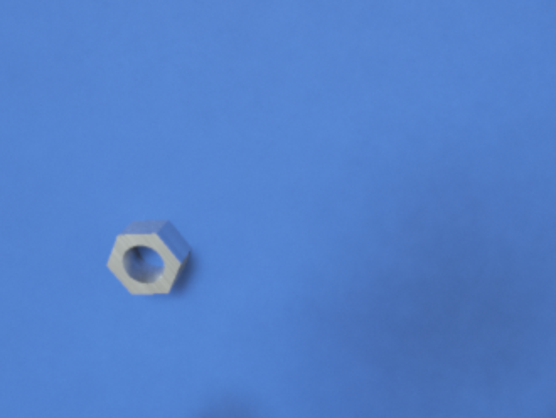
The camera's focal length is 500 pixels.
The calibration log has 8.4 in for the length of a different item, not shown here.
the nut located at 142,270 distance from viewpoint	5.2 in
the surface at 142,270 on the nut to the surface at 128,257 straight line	0.2 in
